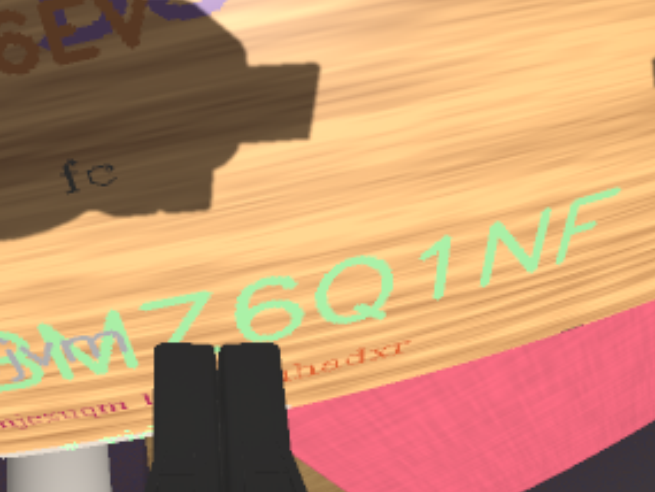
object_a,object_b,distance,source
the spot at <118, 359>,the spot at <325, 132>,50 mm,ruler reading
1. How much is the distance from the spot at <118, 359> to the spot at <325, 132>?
50 mm.
